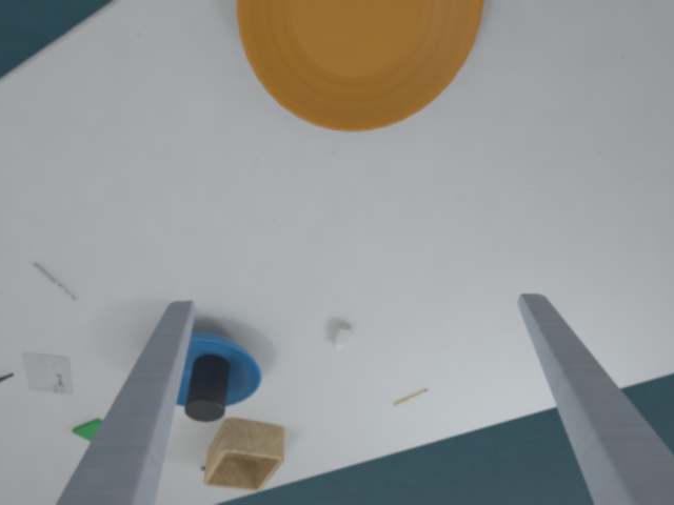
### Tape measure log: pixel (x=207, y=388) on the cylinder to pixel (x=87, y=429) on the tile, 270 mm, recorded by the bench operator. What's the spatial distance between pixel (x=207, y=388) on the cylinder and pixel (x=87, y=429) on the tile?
270 mm.

